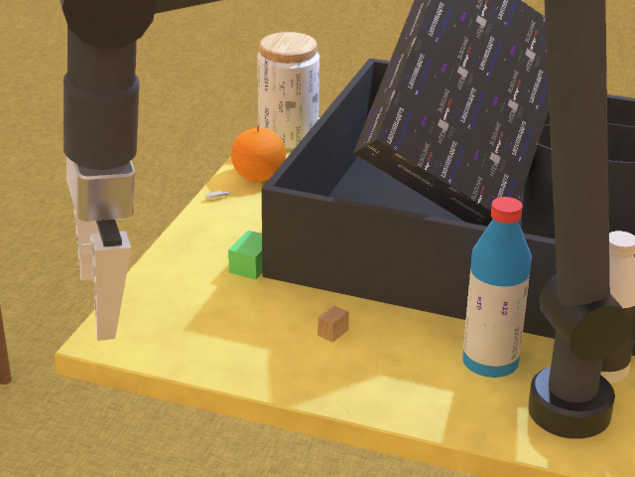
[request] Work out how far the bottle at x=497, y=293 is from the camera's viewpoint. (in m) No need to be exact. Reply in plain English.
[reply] The depth is 1.23 meters.
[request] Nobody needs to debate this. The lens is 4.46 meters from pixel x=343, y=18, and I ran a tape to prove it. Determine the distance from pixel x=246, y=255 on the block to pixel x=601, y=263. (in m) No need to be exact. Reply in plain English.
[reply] It comes to 0.47 meters.
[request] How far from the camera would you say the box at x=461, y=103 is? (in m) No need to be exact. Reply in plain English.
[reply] The depth is 1.38 meters.
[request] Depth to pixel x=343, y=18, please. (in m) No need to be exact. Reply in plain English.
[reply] 4.46 meters, as you mentioned.
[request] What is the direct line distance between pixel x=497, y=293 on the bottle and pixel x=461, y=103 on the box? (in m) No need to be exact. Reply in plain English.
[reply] 0.26 meters
